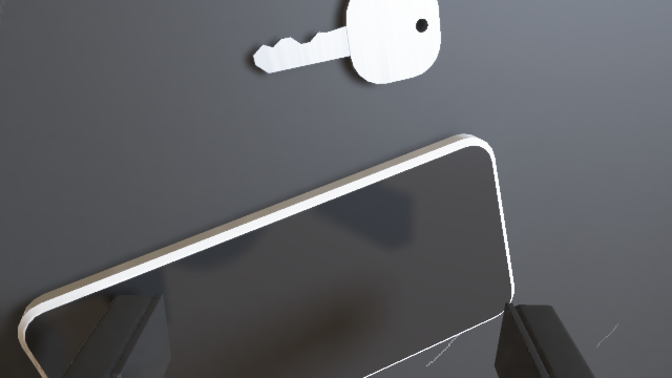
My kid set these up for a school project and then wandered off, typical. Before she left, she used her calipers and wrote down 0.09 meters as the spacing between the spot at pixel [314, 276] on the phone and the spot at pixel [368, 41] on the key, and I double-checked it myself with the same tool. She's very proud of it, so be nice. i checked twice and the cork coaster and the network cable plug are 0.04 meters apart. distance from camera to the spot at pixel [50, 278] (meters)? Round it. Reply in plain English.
0.18 meters from the camera.

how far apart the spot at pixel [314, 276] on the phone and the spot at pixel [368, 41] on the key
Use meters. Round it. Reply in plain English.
0.09 meters, as you mentioned.

